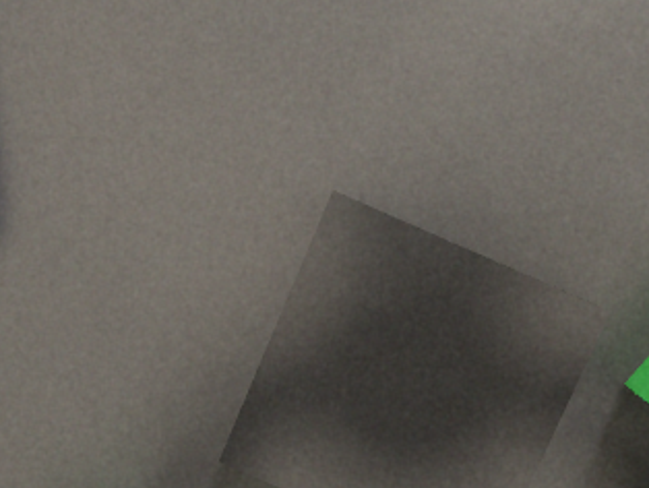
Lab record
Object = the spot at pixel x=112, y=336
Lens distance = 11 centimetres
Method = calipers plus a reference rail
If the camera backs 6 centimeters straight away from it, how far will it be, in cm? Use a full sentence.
That would be 17 centimeters.

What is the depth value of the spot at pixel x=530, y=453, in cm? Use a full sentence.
The spot at pixel x=530, y=453 sits 9.5 centimeters from the camera.

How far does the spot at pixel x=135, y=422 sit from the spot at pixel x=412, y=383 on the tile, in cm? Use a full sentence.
Measured in 3D, the distance from the spot at pixel x=412, y=383 on the tile to the spot at pixel x=135, y=422 is 4.6 centimeters.

